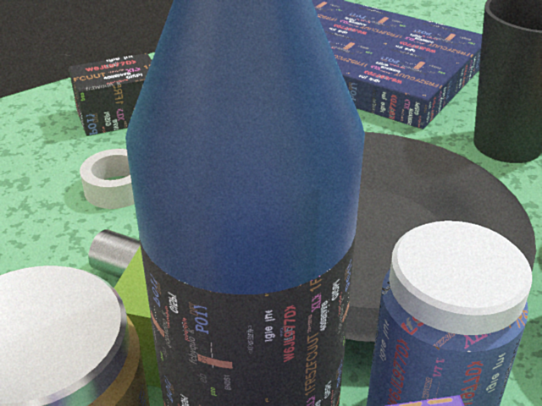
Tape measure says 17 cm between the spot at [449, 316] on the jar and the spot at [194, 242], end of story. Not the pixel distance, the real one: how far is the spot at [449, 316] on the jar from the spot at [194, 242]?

17 cm

